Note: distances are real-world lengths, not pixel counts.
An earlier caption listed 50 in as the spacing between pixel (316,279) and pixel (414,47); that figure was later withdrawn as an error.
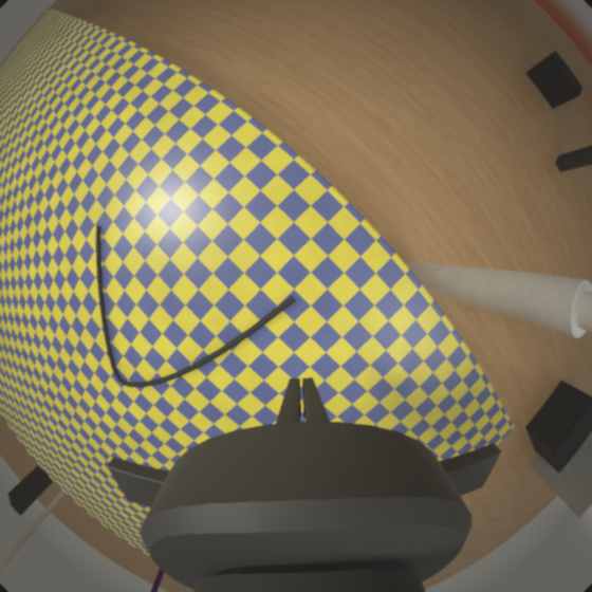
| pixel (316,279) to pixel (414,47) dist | 58 in |
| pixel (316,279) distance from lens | 9 in |
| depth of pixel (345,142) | 33 in |
